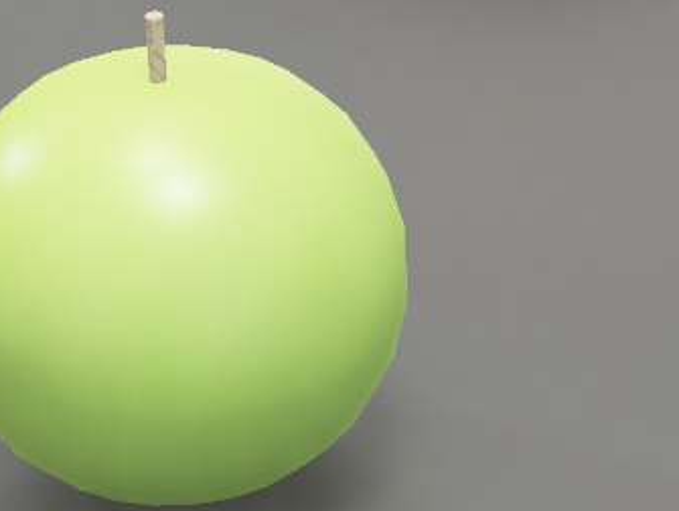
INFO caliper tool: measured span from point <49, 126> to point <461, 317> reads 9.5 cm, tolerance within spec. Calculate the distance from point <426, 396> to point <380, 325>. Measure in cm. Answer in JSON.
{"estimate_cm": 4.5}
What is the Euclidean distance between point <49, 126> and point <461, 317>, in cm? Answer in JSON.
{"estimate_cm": 9.5}
